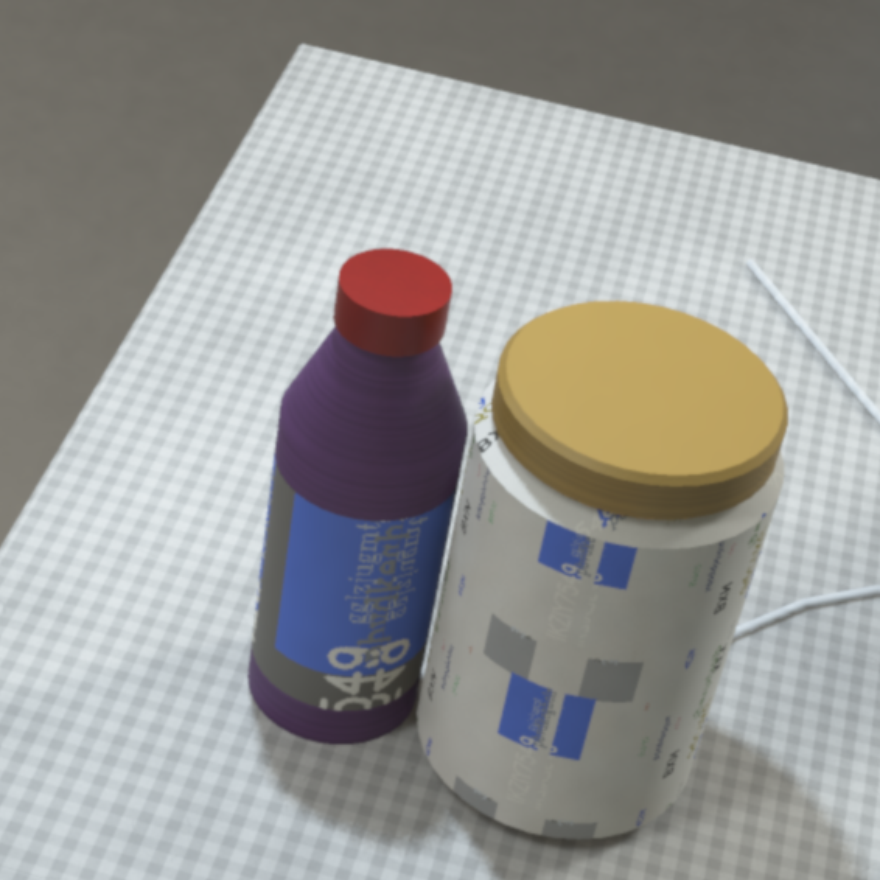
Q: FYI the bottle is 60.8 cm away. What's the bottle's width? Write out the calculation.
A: Distance from the camera = 60.8 cm (given)
Opposite edges: (271, 484), (453, 508)
Size in pixels = √((453 - 271)² + (508 - 484)²) = 184 px
Focal length ≈ 2210 px
Physical size = distance from the camera · size in pixels / focal length = 60.8 · 184 / 2210 = 5.1 cm
